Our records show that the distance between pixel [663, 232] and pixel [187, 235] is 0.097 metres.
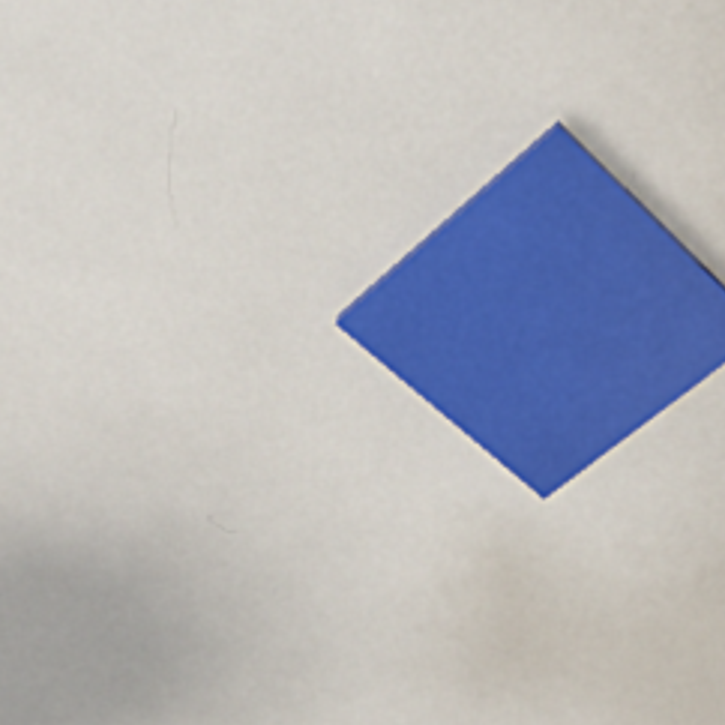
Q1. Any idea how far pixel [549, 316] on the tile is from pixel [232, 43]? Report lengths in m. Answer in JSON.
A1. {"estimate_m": 0.084}

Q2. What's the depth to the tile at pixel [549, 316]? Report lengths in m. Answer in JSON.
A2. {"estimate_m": 0.244}

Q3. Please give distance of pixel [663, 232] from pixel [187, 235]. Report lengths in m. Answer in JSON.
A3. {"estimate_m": 0.097}

